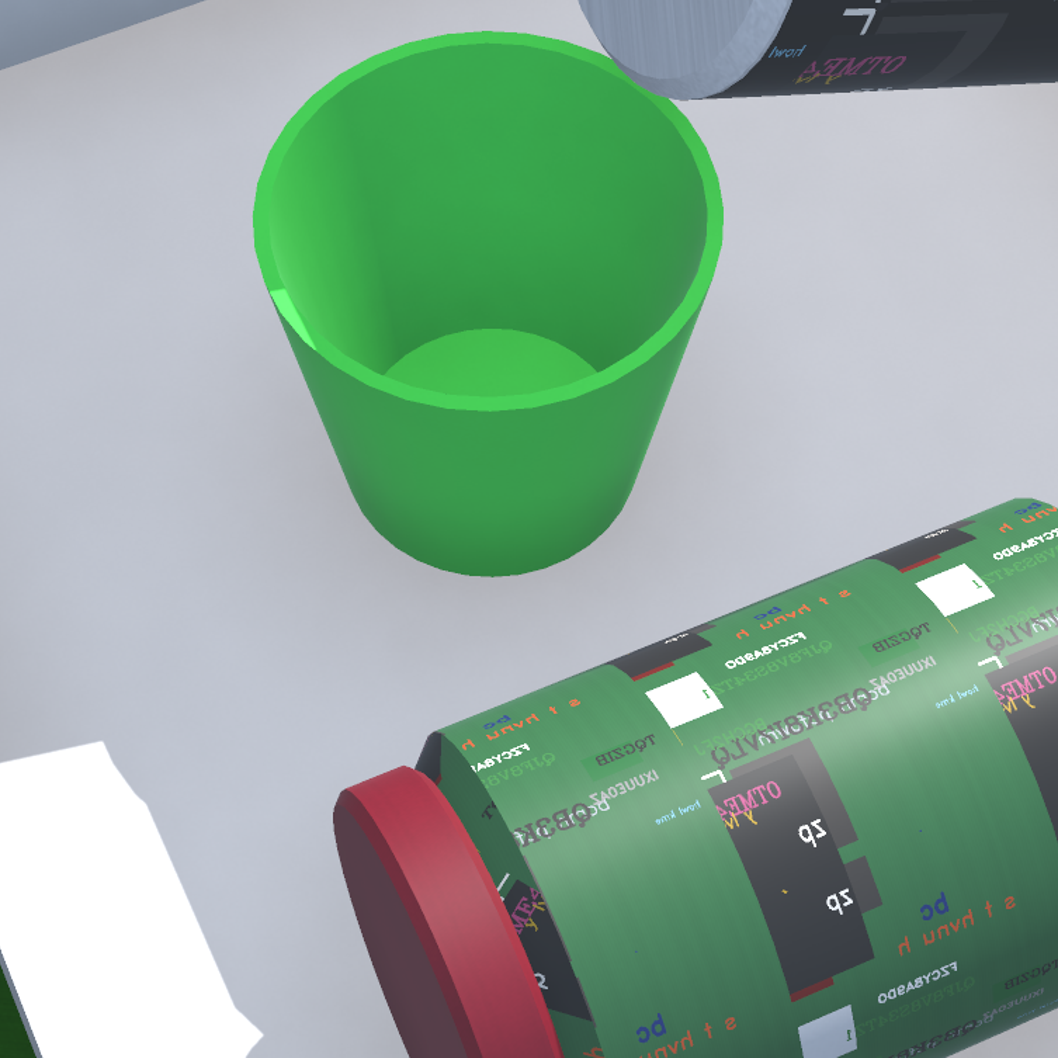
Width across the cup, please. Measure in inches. approximately 3.3 inches
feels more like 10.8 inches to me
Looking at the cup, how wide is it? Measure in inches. approximately 3.3 inches
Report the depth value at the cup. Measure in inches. approximately 25.6 inches
